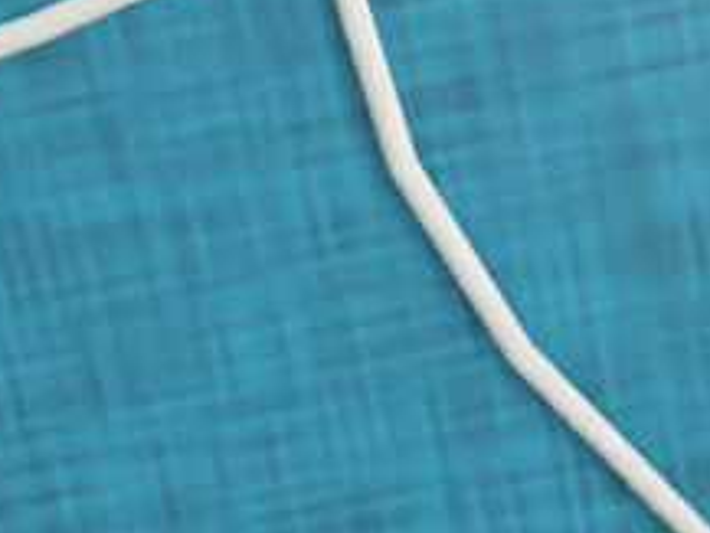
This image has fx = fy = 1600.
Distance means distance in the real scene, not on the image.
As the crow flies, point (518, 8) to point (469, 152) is 2 cm.
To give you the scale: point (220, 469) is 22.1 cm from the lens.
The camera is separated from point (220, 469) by 22.1 cm.
